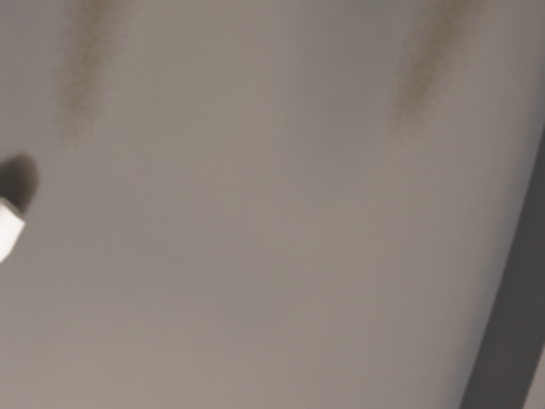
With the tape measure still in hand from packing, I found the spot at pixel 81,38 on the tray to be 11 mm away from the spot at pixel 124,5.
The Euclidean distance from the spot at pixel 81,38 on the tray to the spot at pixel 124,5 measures 11 mm.
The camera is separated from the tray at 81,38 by 178 mm.
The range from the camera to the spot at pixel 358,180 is 188 mm.
